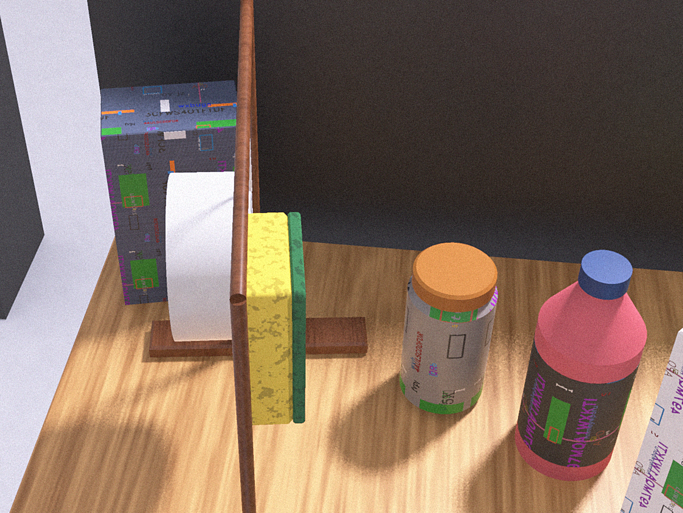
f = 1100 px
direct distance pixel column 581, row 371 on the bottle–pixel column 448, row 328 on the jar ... 0.09 m.
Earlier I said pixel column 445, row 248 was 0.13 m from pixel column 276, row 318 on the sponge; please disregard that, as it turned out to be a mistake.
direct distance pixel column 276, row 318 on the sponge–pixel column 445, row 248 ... 0.27 m.
